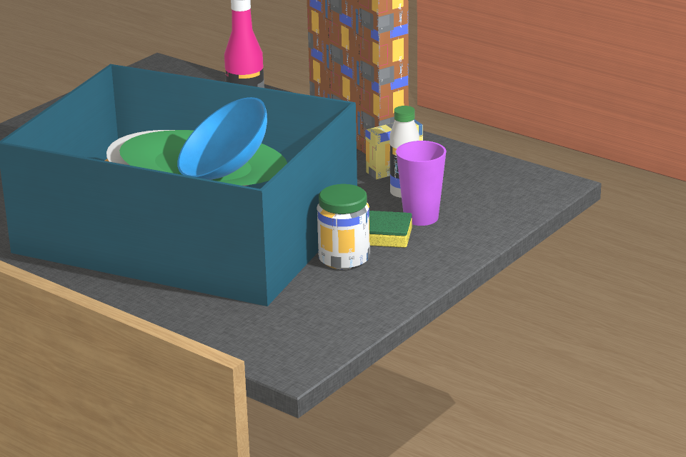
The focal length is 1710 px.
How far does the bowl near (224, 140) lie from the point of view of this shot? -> 2.38 m
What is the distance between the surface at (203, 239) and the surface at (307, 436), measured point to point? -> 1.09 m
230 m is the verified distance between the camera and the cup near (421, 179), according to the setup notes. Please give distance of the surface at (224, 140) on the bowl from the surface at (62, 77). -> 2.57 m
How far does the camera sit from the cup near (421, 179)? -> Roughly 2.41 m. The 230 m figure must have the wrong number or unit.
